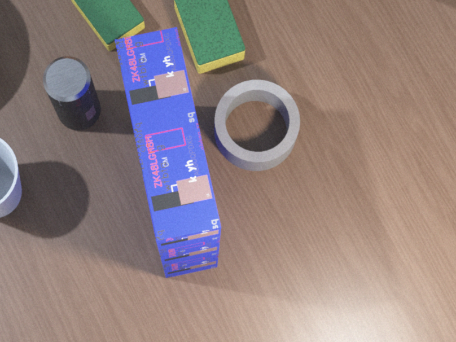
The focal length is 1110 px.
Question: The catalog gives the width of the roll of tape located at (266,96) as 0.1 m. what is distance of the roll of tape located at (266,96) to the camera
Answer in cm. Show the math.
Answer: Physical span = 10.0 cm (as stated)
Endpoints: (214, 125), (299, 125)
Span in pixels = 299 - 214 = 85 px
Depth = focal length * physical span / span in pixels = 1110 * 10.0 / 85 = 130.6 cm
